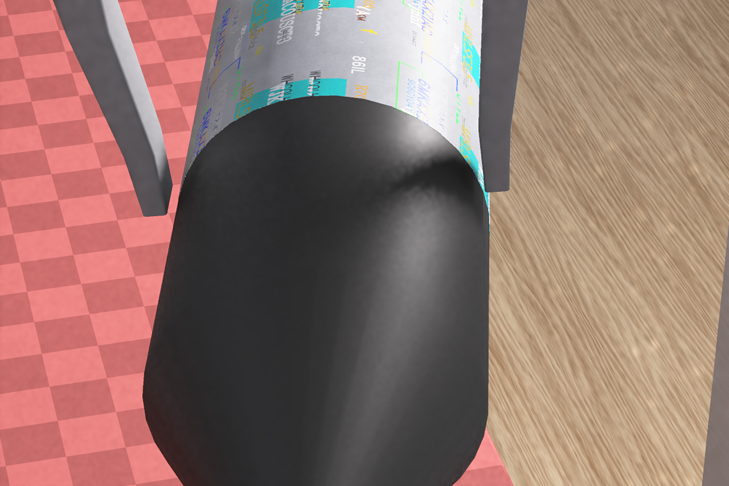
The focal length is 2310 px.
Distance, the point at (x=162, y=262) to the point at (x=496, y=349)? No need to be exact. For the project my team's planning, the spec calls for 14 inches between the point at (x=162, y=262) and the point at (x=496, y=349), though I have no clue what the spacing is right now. 50 inches or so.
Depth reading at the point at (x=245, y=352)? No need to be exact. Somewhere near 22 inches.
